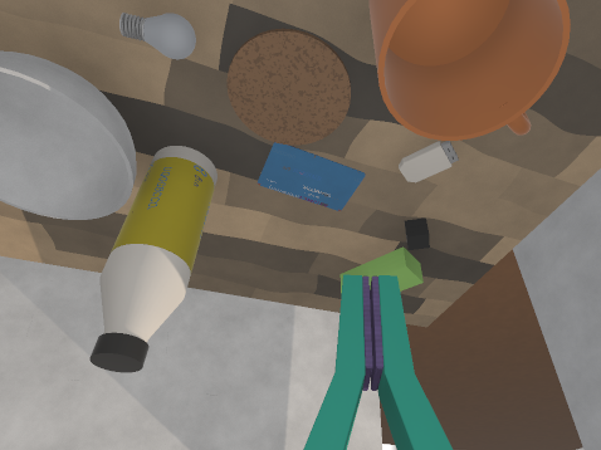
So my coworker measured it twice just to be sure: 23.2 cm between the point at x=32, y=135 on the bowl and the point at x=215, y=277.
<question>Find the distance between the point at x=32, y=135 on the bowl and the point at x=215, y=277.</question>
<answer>23.2 cm.</answer>
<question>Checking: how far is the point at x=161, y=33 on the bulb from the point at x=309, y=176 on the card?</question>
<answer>16 cm.</answer>
